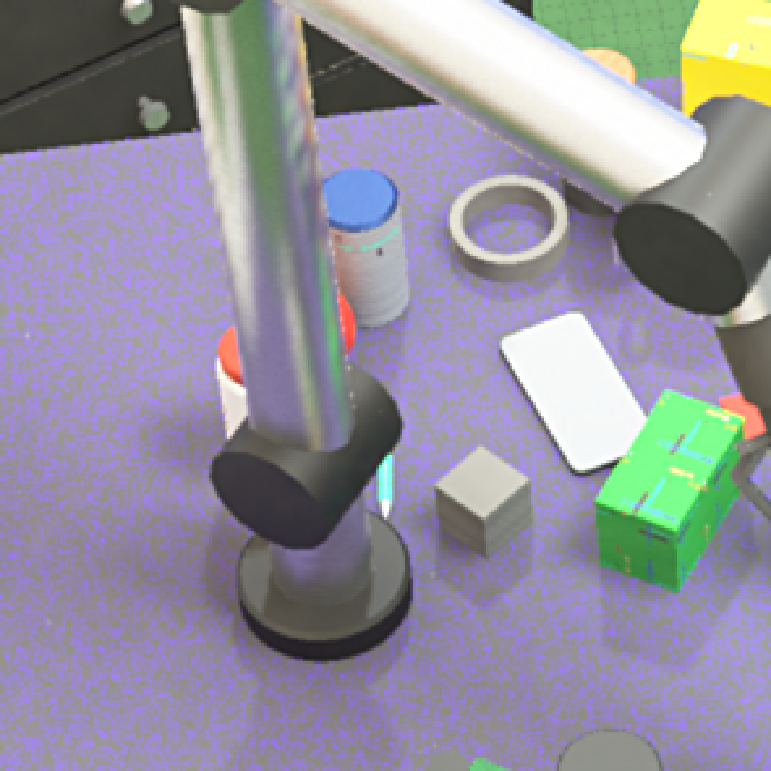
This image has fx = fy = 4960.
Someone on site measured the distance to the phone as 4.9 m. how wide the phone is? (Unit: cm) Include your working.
Depth = 490.0 cm (from the question)
Edge pixels: (539, 414), (615, 368)
Apparent span = √((615 - 539)² + (414 - 368)²) = 89 px
Physical span = depth · apparent span / focal length = 490.0 · 89 / 4960 = 8.8 cm
